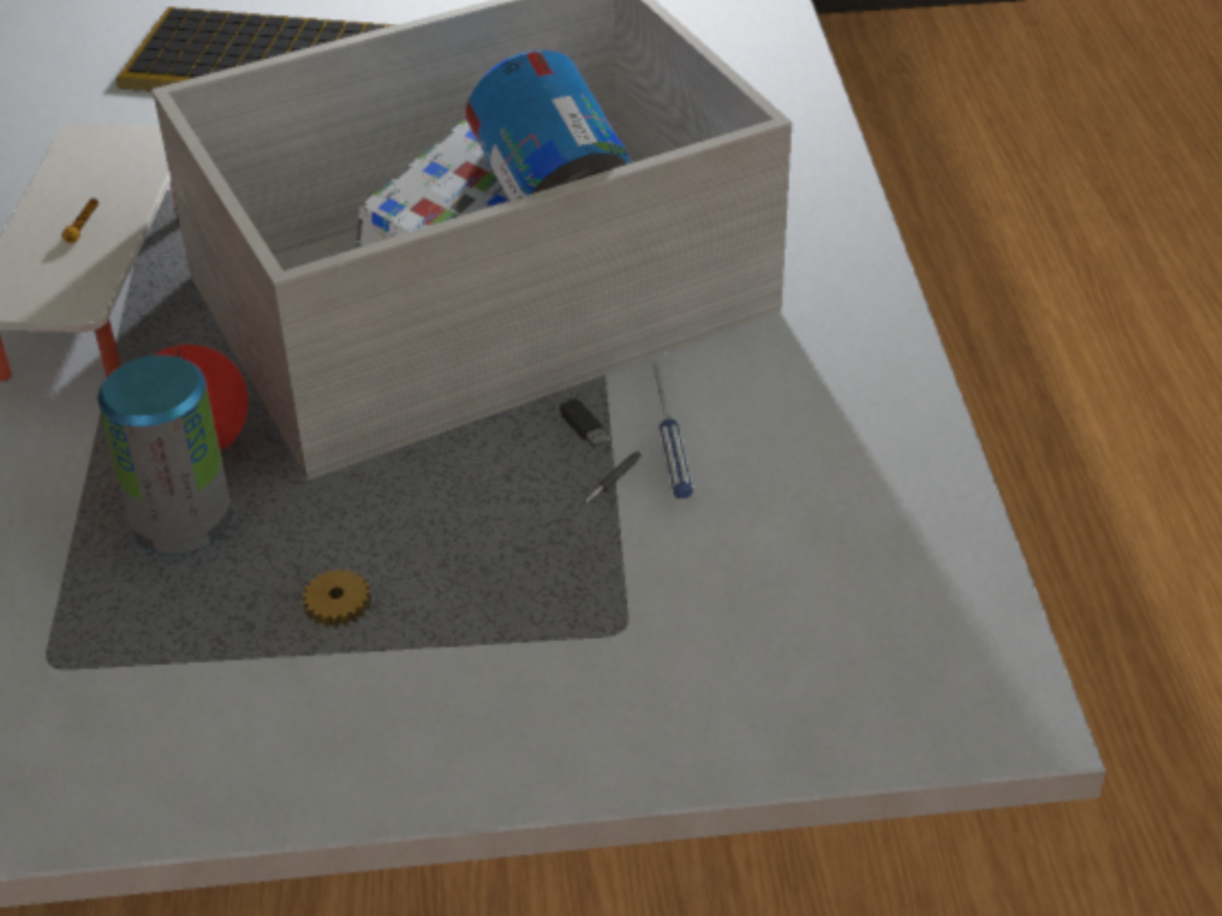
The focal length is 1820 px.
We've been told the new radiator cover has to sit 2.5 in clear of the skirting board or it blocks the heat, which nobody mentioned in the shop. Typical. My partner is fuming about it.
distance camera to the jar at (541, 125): 48.5 in
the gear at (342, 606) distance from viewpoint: 44.9 in
